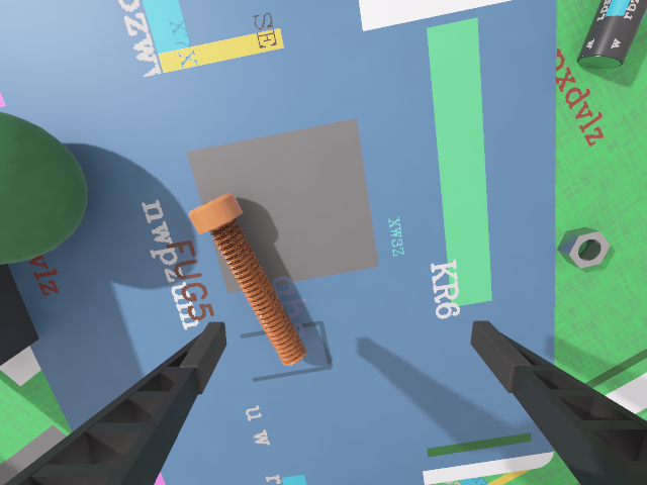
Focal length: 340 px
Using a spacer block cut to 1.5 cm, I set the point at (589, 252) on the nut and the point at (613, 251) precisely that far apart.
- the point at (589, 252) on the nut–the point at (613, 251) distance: 1.5 cm
